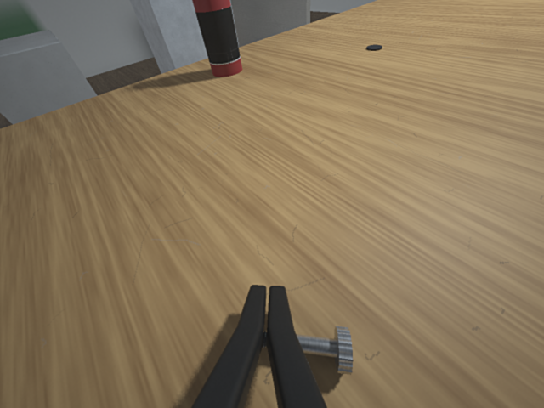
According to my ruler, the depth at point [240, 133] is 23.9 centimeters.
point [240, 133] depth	23.9 centimeters
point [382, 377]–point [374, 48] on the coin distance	45.1 centimeters
